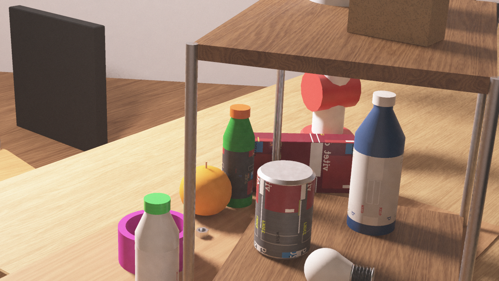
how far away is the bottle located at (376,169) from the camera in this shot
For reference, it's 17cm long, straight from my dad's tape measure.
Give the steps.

Physical span ≈ 17.0 cm (given)
Edges: (369, 235), (385, 90)
Span in the image = √((385 - 369)² + (235 - 90)²) = 146 px
Focal length ≈ 790 px
Distance from the camera = focal length · physical span / span in the image = 790 · 17.0 / 146 = 92.0 cm
